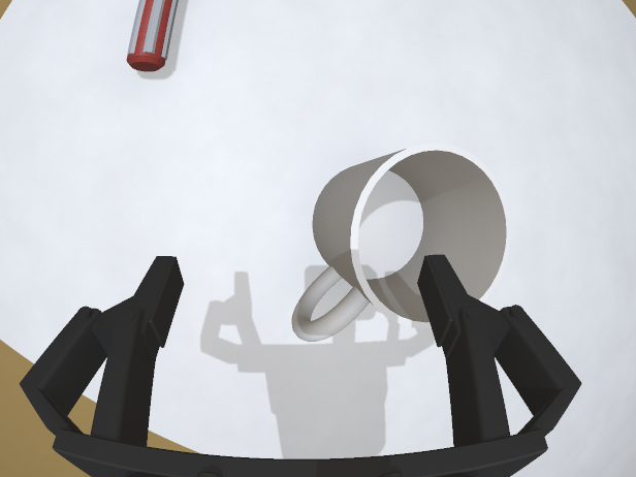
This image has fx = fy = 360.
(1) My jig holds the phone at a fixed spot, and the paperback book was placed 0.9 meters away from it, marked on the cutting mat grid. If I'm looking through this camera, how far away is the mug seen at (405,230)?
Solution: 0.231 meters
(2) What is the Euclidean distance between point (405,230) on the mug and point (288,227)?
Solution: 0.076 meters
